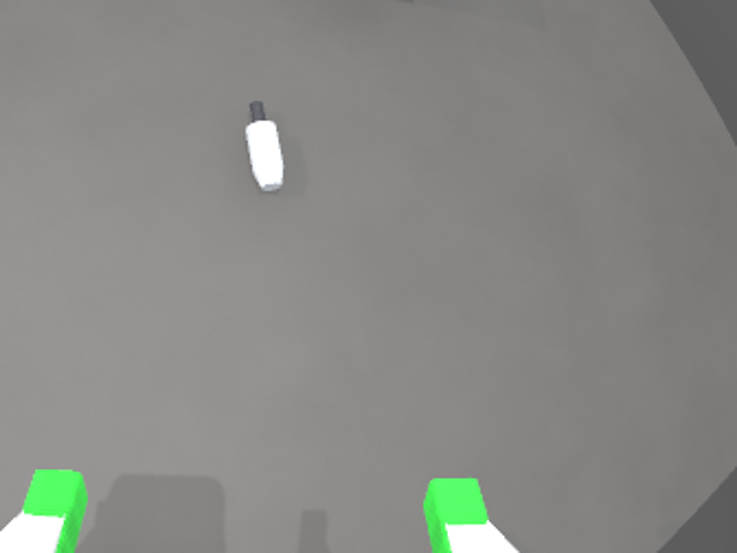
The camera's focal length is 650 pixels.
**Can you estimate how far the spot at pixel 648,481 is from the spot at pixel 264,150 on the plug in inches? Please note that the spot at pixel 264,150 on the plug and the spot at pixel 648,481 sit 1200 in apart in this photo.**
Roughly 8.7 in. The 1200 in figure must have the wrong number or unit.

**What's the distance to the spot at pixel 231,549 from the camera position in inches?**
Estimated at 7.8 in.

